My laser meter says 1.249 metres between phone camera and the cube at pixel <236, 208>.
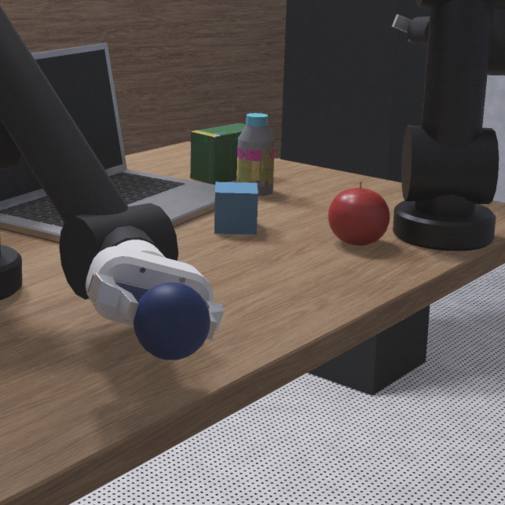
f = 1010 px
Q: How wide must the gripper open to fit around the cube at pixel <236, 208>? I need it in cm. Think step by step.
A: Distance ≈ 124.9 cm (given)
Edges: (214, 207), (257, 208)
Size in pixels = √((257 − 214)² + (208 − 207)²) = 43 px
Real size = distance × size in pixels / focal length = 124.9 × 43 / 1010 = 5.3 cm
